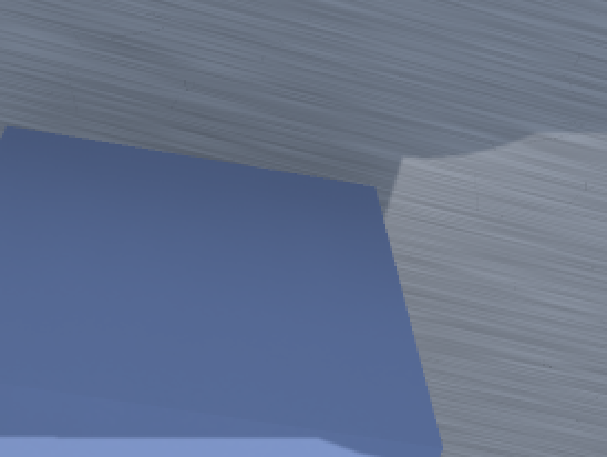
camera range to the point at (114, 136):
144 mm
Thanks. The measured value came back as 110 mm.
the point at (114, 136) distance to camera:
110 mm
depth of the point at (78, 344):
80 mm
